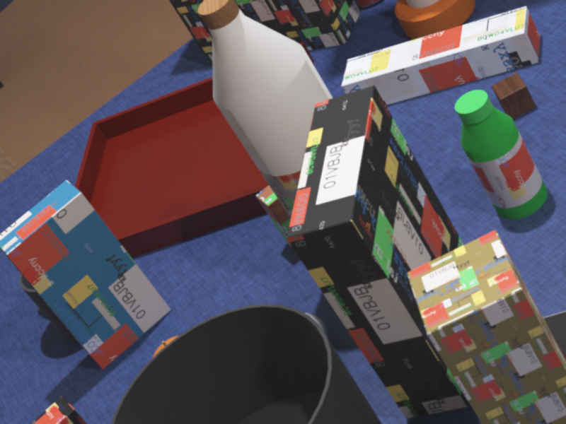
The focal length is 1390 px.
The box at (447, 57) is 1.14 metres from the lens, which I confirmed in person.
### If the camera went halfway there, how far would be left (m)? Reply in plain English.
Going by the figure you gave, it's 0.57 metres.

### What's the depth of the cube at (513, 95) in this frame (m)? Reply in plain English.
That's 1.08 metres.

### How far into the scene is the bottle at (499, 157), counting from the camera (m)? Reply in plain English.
The camera is 0.97 metres from the bottle at (499, 157).

